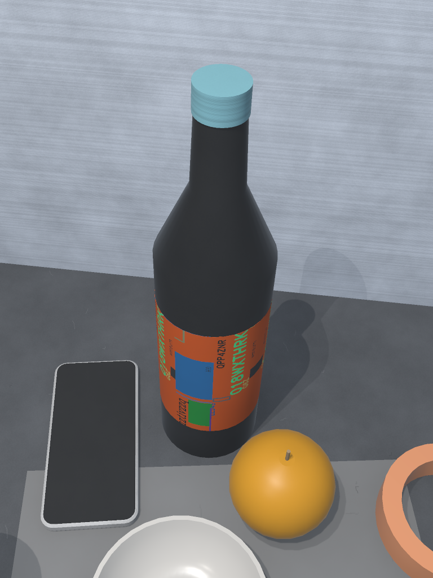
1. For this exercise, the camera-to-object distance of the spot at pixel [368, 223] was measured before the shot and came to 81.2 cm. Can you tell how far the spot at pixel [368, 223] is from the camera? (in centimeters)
81.2 cm
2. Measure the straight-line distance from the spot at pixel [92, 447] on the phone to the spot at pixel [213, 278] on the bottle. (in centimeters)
approx. 25.5 cm
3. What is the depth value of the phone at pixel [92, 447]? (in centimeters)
approx. 63.6 cm
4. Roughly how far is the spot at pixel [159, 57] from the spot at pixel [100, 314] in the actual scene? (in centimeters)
approx. 28.1 cm
